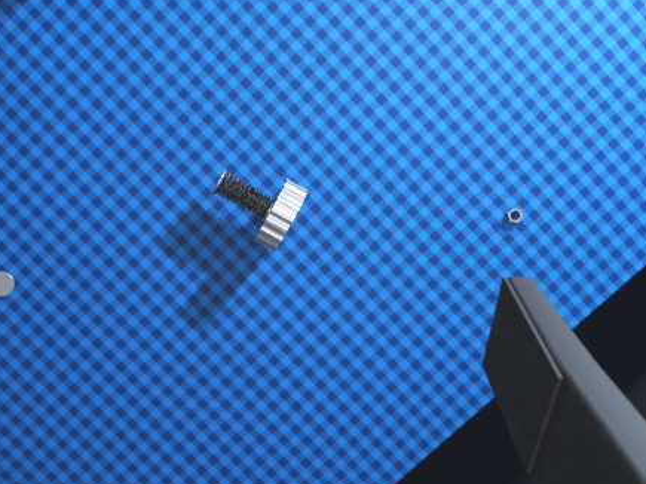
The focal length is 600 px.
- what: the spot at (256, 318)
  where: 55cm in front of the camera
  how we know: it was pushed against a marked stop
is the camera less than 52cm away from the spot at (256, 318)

no

